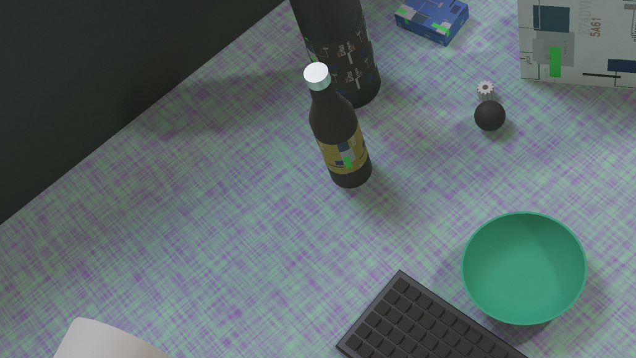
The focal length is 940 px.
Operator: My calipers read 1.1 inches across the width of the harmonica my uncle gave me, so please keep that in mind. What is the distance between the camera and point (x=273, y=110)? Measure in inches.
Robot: 55.1 inches.
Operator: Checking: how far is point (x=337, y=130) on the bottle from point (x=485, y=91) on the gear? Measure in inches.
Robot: 10 inches.
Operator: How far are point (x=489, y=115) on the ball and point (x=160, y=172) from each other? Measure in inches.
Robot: 19.1 inches.
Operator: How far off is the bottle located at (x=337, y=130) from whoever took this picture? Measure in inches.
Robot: 46.5 inches.
